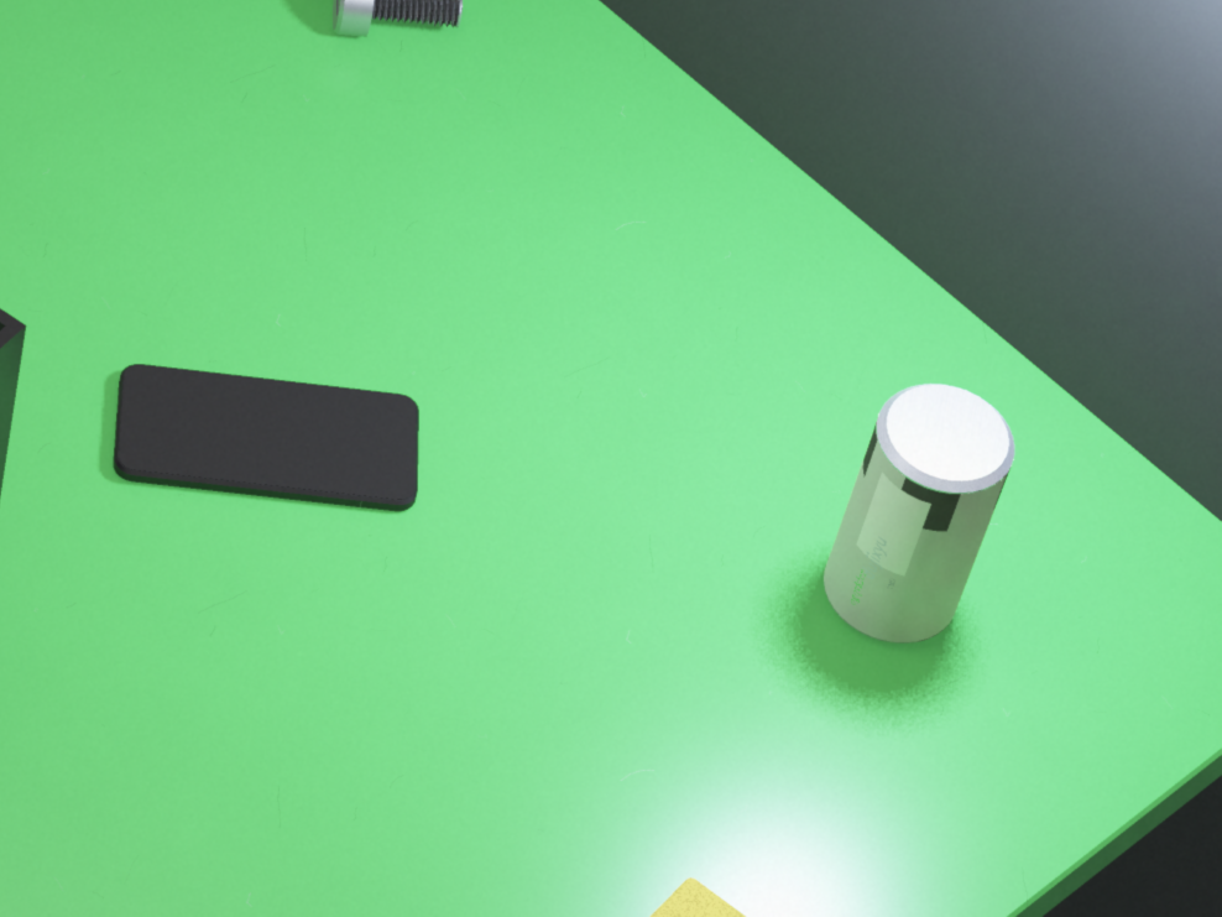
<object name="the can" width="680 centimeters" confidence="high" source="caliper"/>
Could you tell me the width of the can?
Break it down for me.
680 centimeters can't be right, so I'll go by the picture.
Depth ≈ 234.9 cm
Edges: (852, 489), (983, 538)
Apparent size = √((983 - 852)² + (538 - 489)²) = 140 px
Focal length ≈ 5010 px
Physical size = depth × apparent size / focal length = 234.9 × 140 / 5010 = 6.6 cm
